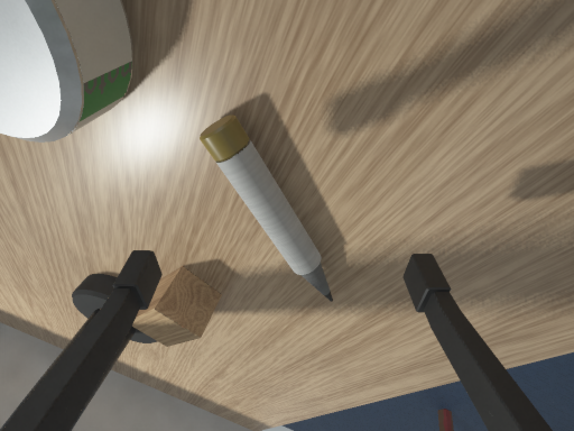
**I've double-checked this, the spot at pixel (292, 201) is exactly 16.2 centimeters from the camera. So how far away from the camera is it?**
16.2 centimeters.

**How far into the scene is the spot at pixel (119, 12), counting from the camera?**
11.1 centimeters.

